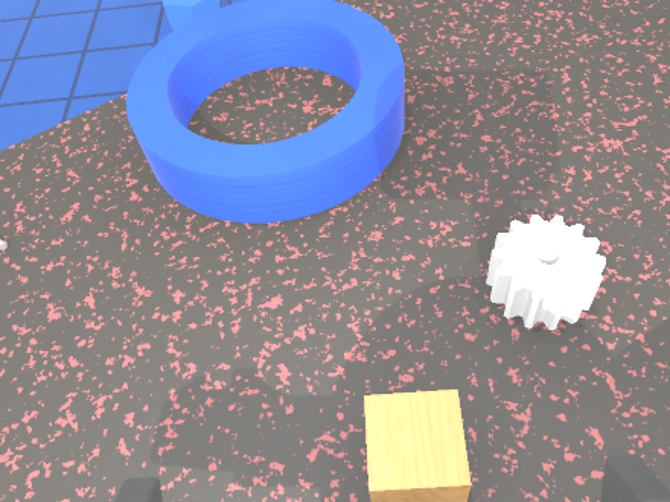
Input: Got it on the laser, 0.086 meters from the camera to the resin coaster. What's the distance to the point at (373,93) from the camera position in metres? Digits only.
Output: 0.23
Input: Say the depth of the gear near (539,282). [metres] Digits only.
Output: 0.182
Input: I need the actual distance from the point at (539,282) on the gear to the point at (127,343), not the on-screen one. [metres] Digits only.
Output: 0.133
